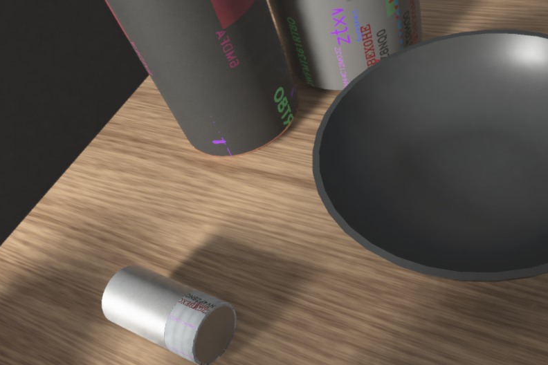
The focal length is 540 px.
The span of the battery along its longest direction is 5.5 cm.
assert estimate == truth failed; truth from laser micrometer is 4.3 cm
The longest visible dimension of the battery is 4.3 cm.
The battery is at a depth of 15.9 cm.
